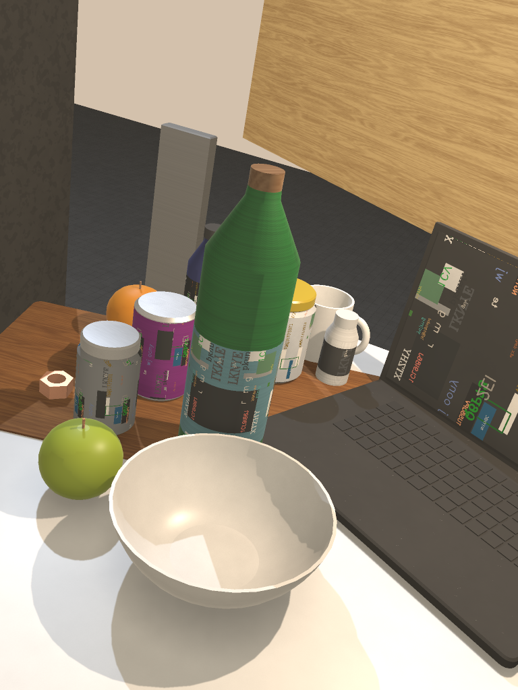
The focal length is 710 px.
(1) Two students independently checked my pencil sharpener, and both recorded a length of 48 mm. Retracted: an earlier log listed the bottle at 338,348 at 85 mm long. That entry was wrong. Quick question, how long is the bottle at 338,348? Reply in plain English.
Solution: It comes to about 101 mm.
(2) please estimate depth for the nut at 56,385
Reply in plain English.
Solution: 787 mm from the camera.
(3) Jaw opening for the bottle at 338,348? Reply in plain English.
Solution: That'd be about 43 mm.
